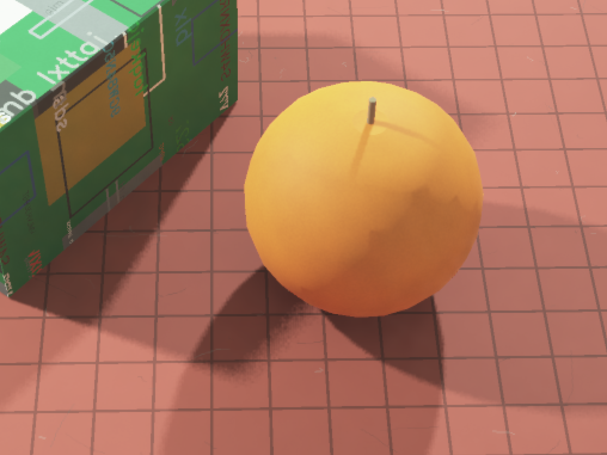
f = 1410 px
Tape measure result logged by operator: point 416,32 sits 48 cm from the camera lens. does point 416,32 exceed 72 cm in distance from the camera No
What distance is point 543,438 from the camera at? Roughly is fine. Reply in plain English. Point 543,438 sits 38 cm from the camera.
